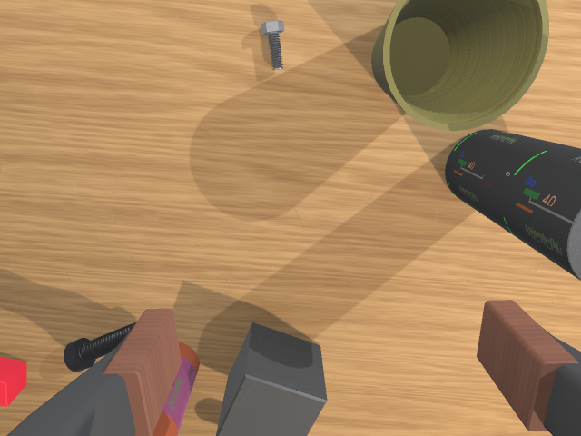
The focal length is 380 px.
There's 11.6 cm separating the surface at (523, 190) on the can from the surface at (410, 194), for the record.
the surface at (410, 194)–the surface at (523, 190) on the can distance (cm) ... 11.6
